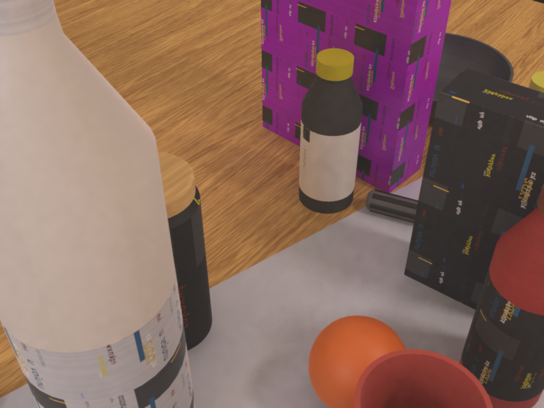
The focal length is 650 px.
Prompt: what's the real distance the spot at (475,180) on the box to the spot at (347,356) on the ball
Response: 14.9 centimeters

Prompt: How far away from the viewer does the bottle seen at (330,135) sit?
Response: 53.8 centimeters

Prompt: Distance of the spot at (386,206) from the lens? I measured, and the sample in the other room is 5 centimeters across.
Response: 58 centimeters

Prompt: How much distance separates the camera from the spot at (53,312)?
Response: 27.4 centimeters

